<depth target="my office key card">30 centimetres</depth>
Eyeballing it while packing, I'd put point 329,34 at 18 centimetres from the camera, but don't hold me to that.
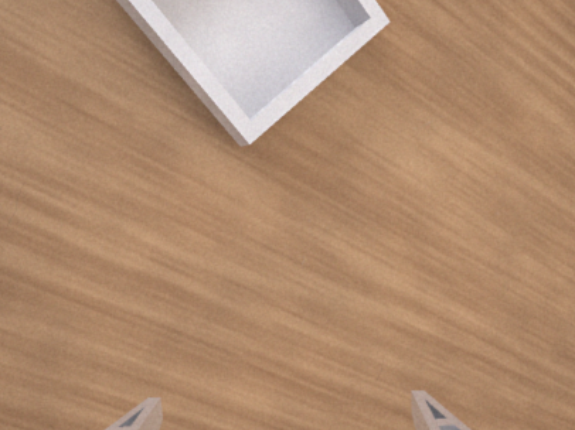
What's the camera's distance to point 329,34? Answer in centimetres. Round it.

The depth is 25 centimetres.

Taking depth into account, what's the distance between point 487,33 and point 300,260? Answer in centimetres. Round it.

Close to 17 centimetres.

